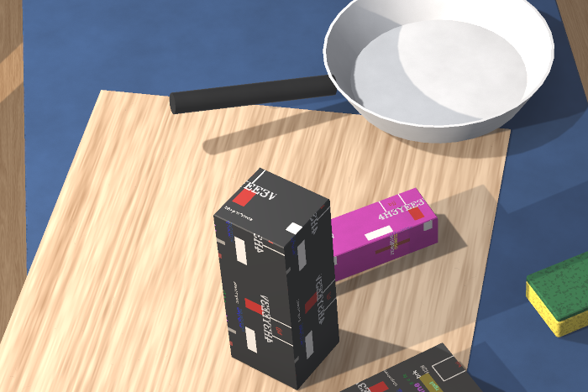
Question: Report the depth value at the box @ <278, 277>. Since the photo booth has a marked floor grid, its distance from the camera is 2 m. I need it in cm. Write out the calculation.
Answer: Distance from the camera ~ 200.0 cm (as stated)
So the depth is 200.0 cm.
